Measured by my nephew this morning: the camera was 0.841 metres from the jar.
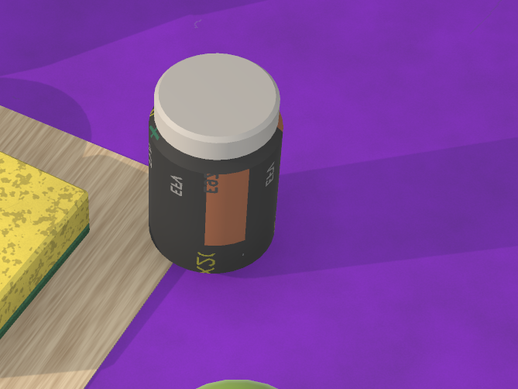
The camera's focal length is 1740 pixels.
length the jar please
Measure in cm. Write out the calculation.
Depth = 84.1 cm (from the question)
Edges: (216, 53), (216, 273)
Size in the image = 273 − 53 = 220 px
Actual size = depth × size in the image ÷ focal length = 84.1 × 220 ÷ 1740 = 10.6 cm
